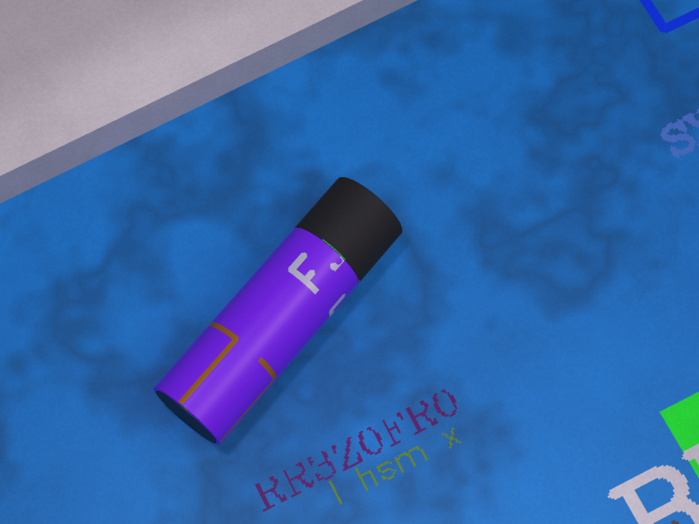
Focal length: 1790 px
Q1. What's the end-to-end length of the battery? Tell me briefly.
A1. The overall length of the battery works out to 2.8 inches.

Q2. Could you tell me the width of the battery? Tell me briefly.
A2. The width across the battery works out to 0.8 inches.

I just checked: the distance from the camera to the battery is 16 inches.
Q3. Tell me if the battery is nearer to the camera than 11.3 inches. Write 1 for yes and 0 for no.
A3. 0

